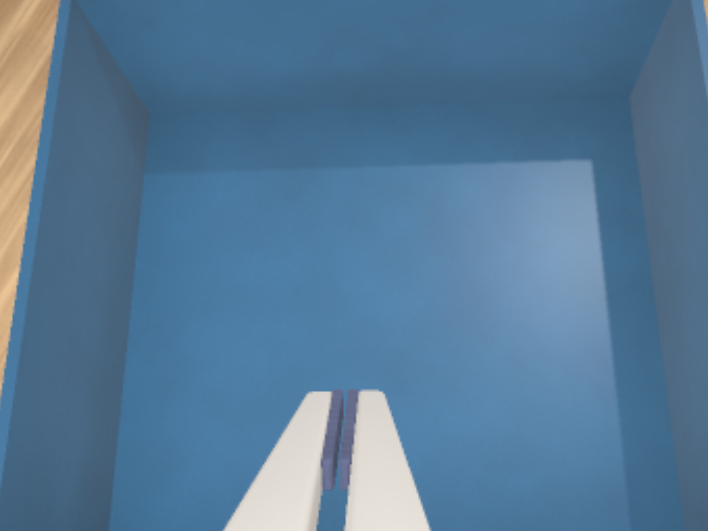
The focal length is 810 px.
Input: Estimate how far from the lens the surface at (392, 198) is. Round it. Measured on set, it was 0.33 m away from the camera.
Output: 0.33 m
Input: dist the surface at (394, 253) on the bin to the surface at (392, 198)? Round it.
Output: About 0.02 m
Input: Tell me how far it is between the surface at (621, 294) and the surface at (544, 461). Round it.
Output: About 0.07 m
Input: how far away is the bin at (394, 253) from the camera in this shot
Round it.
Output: About 0.32 m
